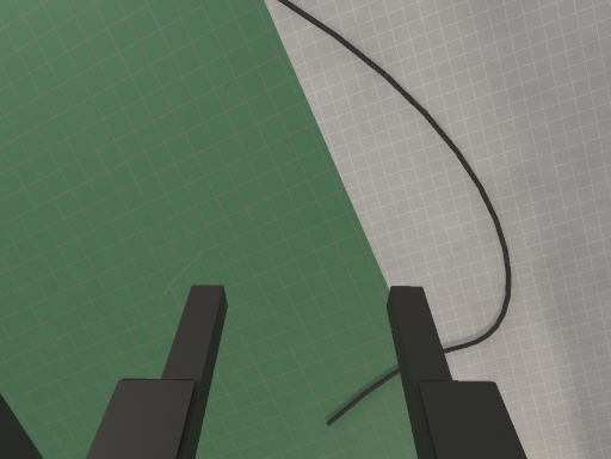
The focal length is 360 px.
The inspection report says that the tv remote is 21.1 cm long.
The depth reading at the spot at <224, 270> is 23.7 cm.
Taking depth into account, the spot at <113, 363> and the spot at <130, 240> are 9.4 cm apart.
